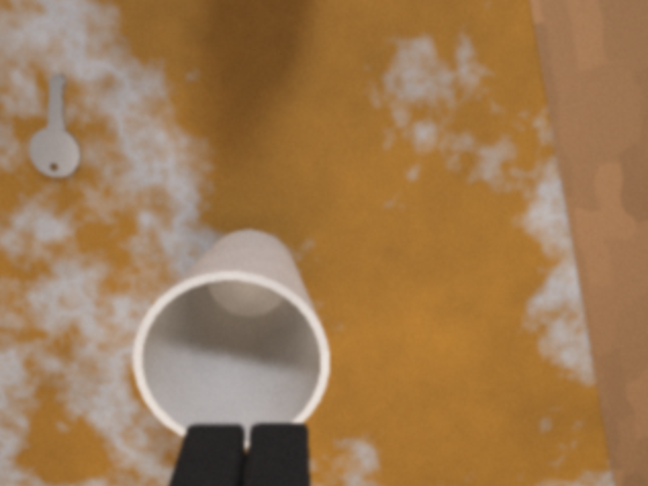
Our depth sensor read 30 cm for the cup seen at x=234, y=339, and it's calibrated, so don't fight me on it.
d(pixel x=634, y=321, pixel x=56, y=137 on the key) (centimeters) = 104.1
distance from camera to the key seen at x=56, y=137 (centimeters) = 29.9
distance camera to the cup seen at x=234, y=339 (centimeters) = 30
